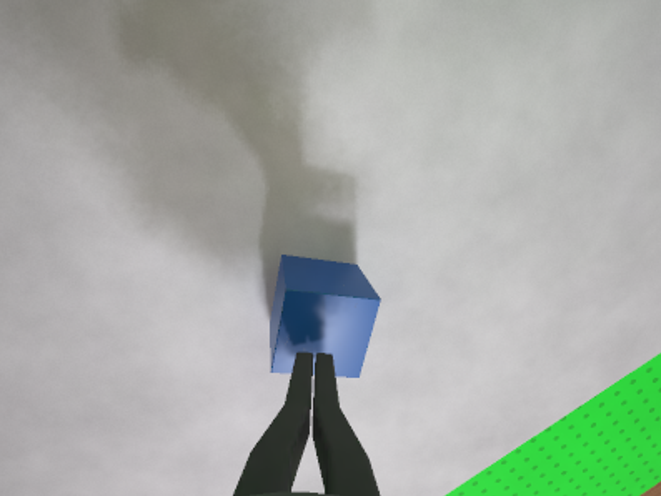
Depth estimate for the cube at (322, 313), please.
5.7 inches
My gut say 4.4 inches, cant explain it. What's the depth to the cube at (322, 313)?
5.7 inches
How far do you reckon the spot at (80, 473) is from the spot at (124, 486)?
1.1 inches
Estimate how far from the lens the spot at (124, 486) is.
8.1 inches
